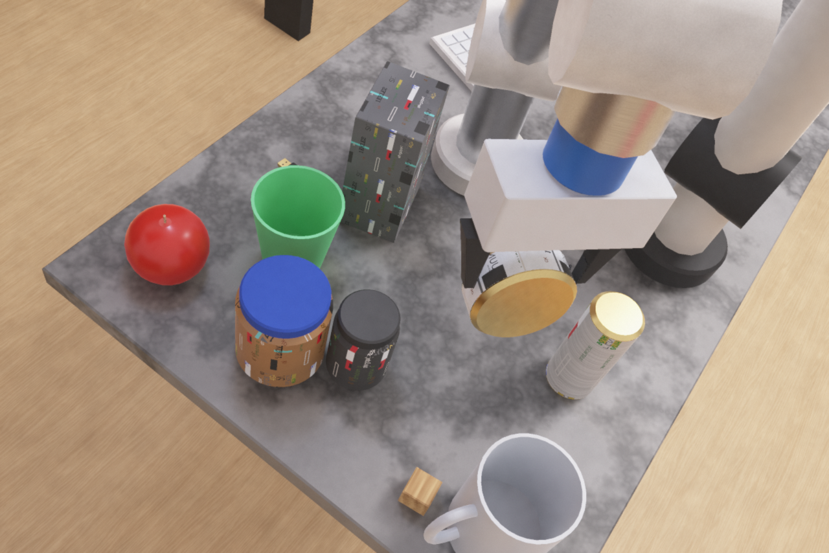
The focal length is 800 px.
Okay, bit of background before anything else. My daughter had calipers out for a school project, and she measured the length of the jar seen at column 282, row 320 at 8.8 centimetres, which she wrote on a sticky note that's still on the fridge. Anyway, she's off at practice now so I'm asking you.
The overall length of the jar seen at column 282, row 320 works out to 8.8 centimetres.
